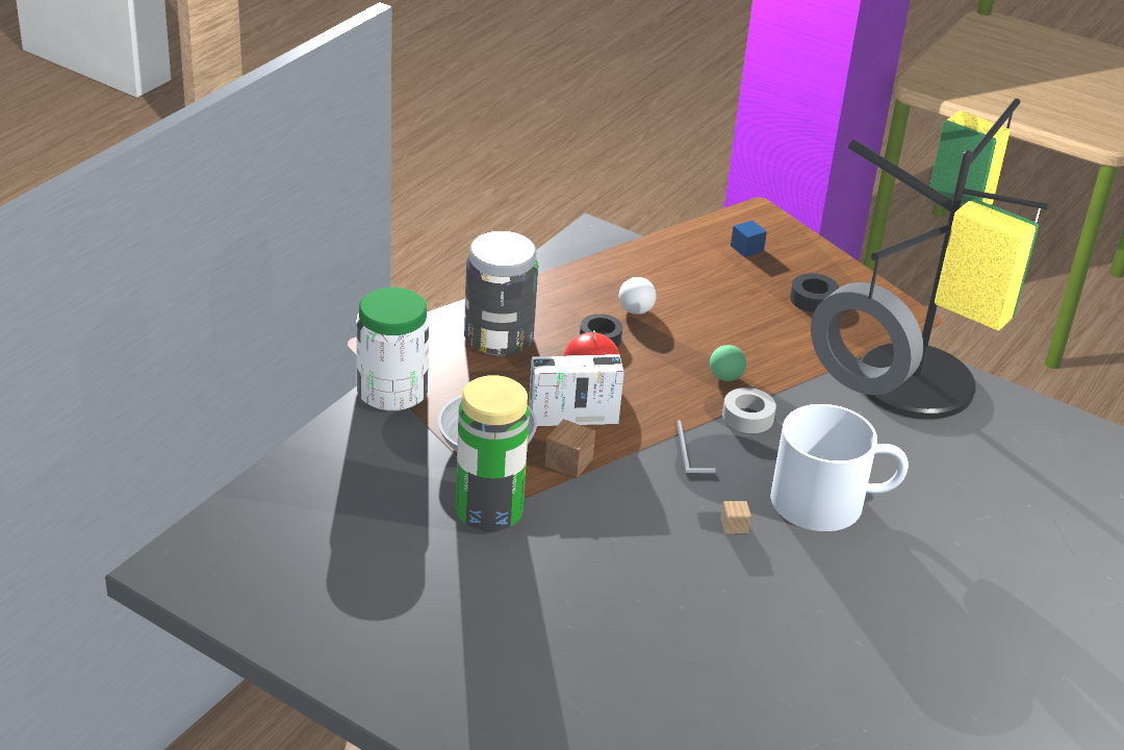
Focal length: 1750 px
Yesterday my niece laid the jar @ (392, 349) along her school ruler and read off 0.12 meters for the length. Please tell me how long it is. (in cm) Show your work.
Physical size = 12.0 cm, as given
So the length is 12.0 cm.
